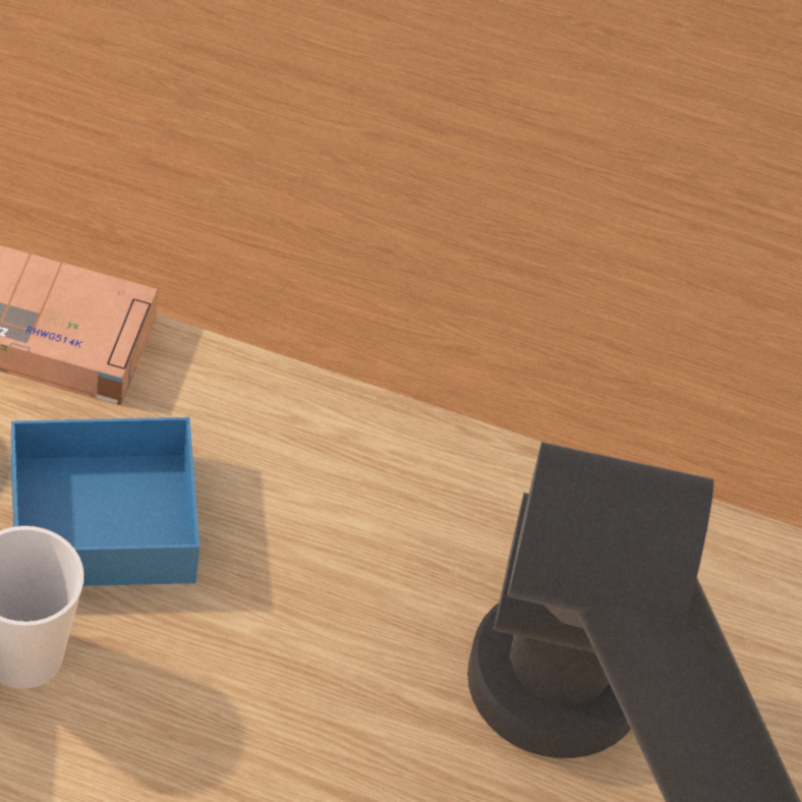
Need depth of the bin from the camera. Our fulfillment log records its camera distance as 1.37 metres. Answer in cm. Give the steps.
Distance from the camera ≈ 137.0 cm (your figure)
No estimate is needed, so the answer is 137.0 cm.
